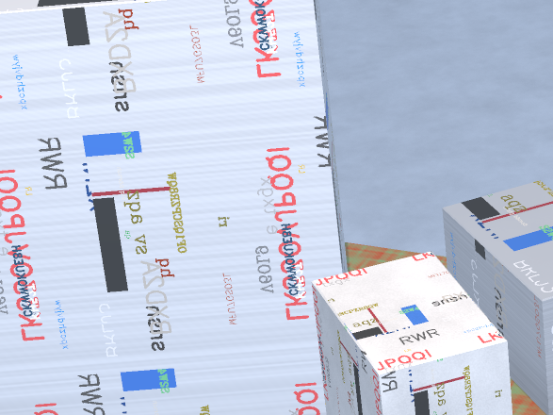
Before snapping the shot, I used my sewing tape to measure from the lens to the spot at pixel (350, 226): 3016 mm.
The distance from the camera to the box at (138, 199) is 1260 mm.
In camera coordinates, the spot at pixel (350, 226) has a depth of 3016 mm.
